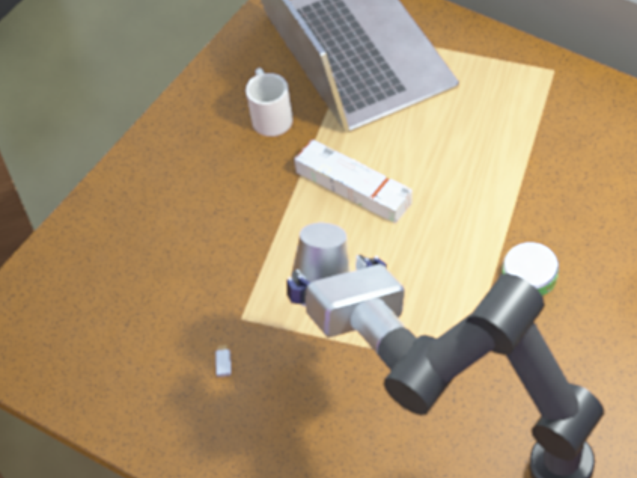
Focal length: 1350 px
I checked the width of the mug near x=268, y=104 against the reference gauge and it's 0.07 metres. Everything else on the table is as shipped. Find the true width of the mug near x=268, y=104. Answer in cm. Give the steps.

Actual size: about 7.0 cm (from the question)
Answer: 7.0 cm
